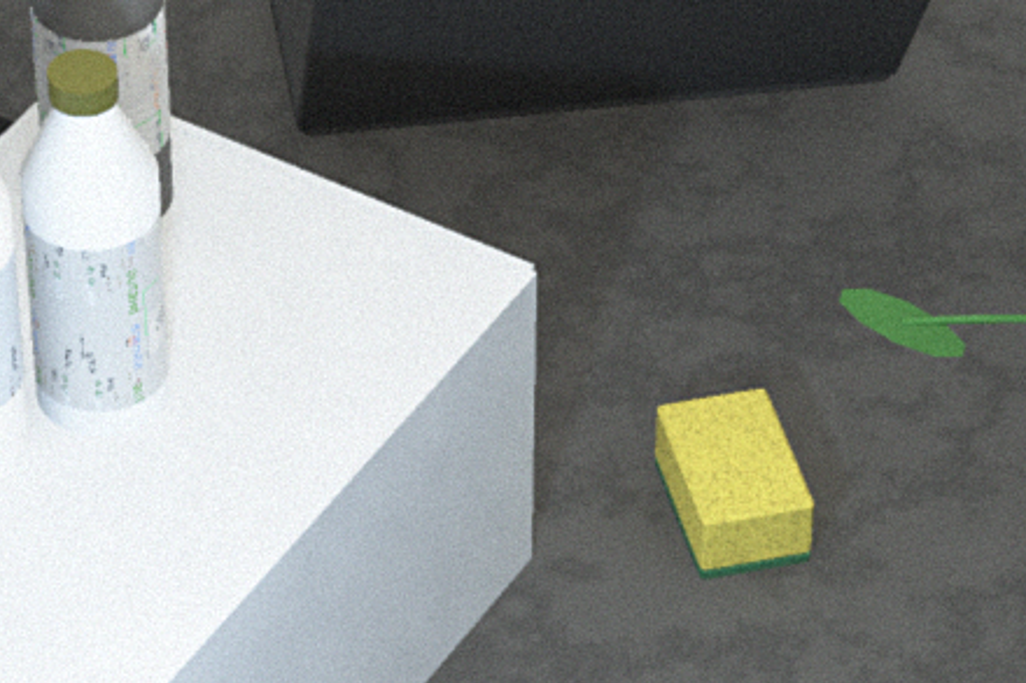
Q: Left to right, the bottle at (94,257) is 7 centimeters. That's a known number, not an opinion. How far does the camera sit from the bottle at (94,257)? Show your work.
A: Real size: about 7.0 cm, as given
Edges: (26, 247), (161, 237)
Size in the image = sqrt((161 - 26)^2 + (247 - 237)^2) = 135 px
Focal length: about 5210 px
Depth = focal length * real size / size in the image = 5210 * 7.0 / 135 = 270.1 cm
